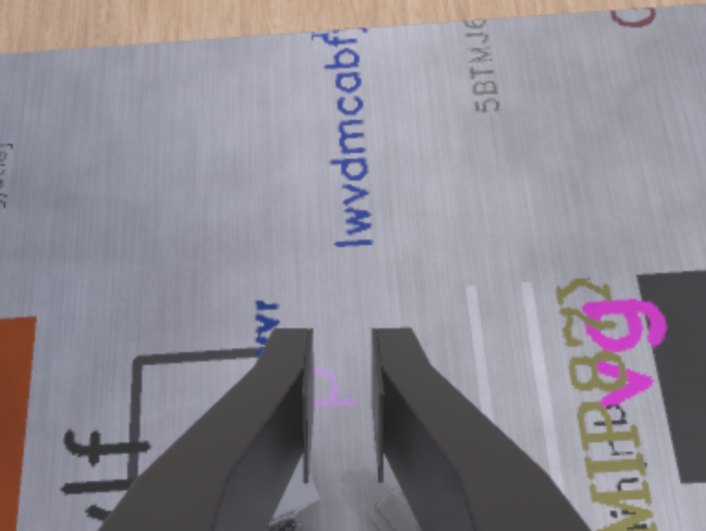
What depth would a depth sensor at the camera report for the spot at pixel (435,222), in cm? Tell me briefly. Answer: The z-distance from the camera to the spot at pixel (435,222) is 27 cm.
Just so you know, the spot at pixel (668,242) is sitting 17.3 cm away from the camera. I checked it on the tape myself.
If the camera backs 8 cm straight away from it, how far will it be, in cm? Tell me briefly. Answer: It works out to 25.3 cm.
